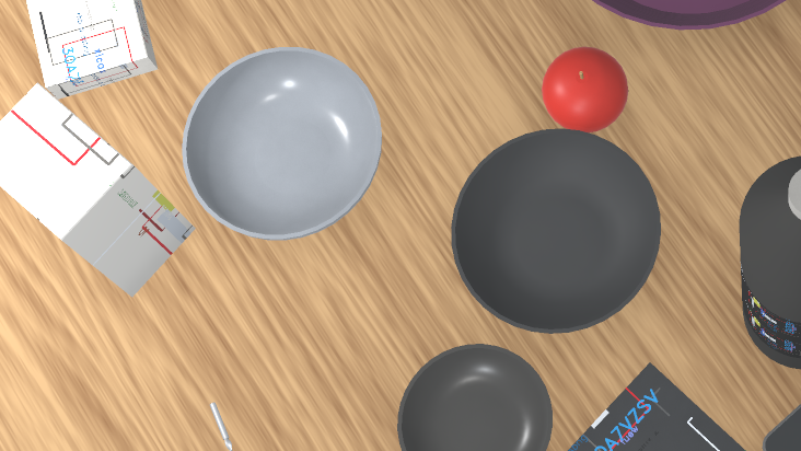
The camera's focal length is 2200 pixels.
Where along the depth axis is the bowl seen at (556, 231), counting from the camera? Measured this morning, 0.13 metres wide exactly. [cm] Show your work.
Real size = 13.0 cm, as given
Endpoints: (451, 230), (660, 230)
Apparent size = 660 - 451 = 209 px
Distance from the camera = focal length * real size / apparent size = 2200 * 13.0 / 209 = 136.8 cm
